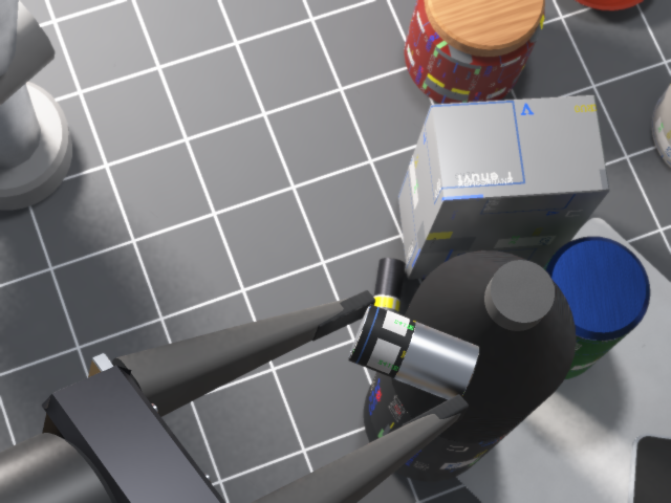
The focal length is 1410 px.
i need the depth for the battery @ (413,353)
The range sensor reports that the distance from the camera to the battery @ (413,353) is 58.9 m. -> About 58.9 cm, going by the photo. Is 58.9 m a typo?
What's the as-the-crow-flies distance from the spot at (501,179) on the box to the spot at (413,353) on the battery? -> 25.9 cm
